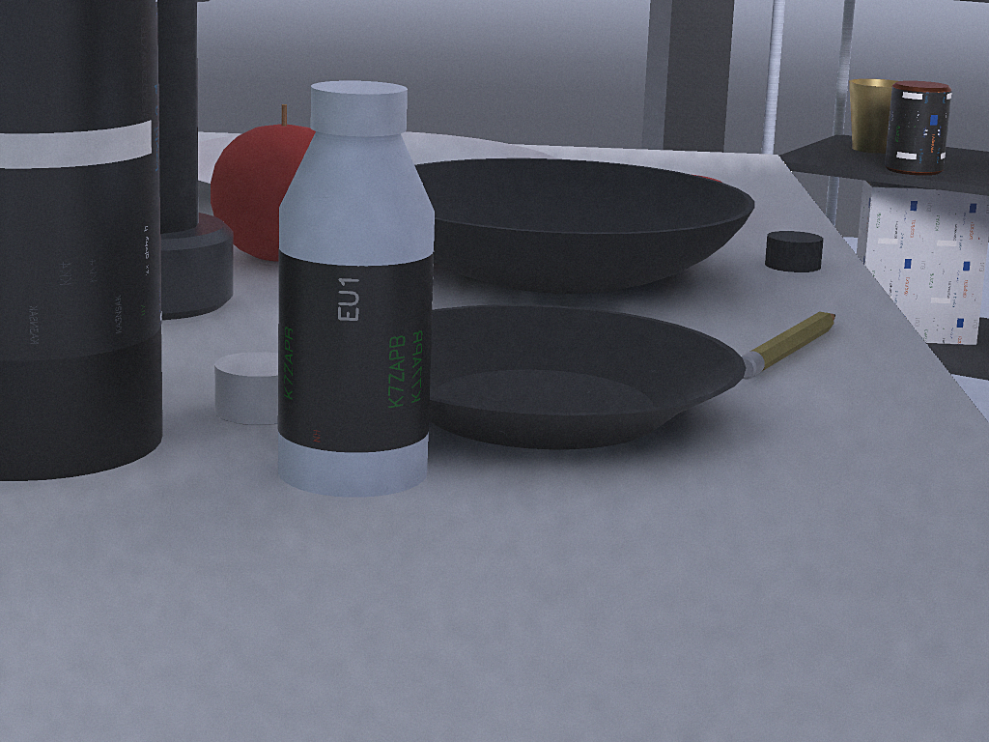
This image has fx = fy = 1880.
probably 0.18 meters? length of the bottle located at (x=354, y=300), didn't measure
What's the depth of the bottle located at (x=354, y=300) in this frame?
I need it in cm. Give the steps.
Physical size ≈ 13.1 cm
Opposite edges: (353, 497), (358, 81)
Size in the image = √((358 − 353)² + (497 − 81)²) = 416 px
Distance = focal length × physical size / size in the image = 1880 × 13.1 / 416 = 59.2 cm
